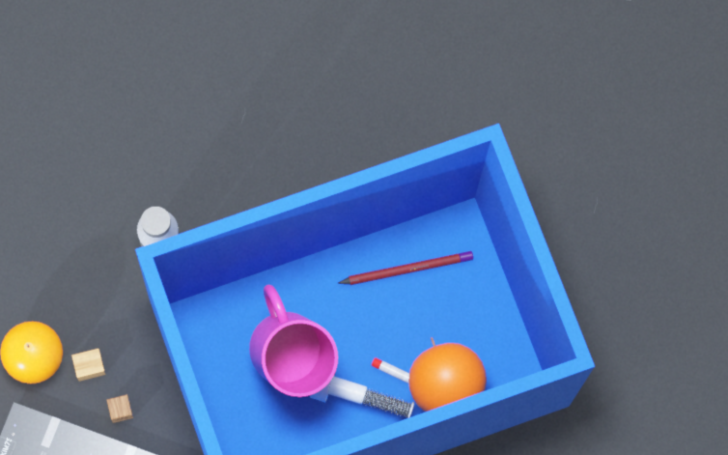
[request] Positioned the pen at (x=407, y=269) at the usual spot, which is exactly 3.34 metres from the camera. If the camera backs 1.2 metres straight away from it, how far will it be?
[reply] It works out to 4.54 metres.
